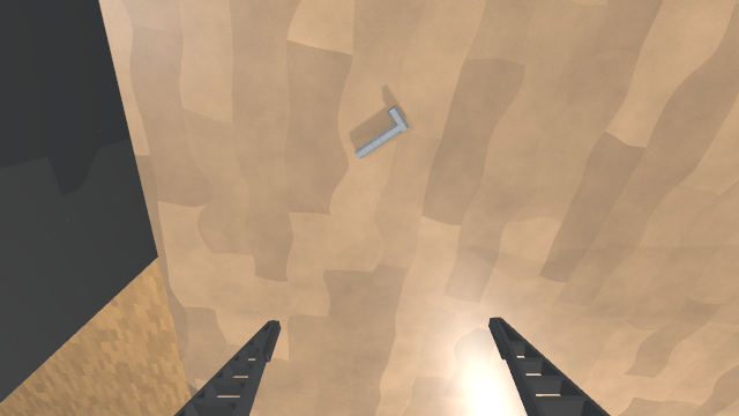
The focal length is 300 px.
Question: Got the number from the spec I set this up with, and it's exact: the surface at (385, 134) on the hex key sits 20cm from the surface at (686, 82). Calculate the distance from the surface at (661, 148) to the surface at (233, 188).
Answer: 32.2cm

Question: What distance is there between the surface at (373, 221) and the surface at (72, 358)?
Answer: I get 190.9cm.

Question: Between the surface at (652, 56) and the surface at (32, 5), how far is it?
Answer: 75.9cm

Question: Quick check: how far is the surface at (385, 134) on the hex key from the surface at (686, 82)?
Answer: No need to estimate: it's 20cm.

